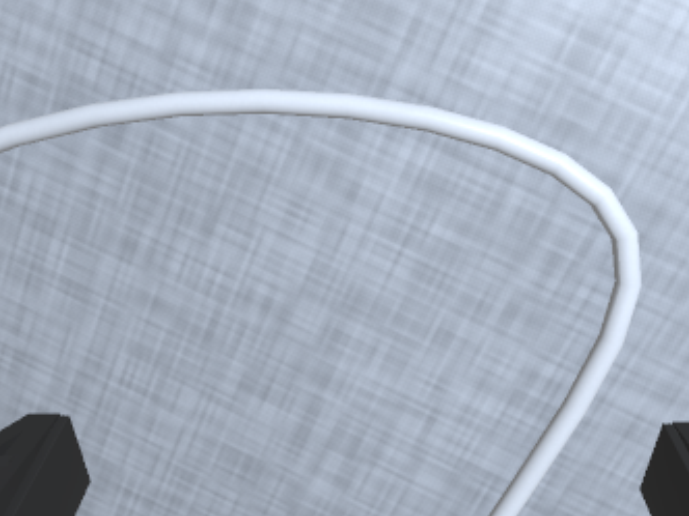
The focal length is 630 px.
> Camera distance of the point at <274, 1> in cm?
12.5
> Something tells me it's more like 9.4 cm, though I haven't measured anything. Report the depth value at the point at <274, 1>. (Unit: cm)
12.5
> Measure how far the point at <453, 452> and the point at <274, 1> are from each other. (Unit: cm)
10.4
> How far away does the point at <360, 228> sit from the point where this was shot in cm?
13.4
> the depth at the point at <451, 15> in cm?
12
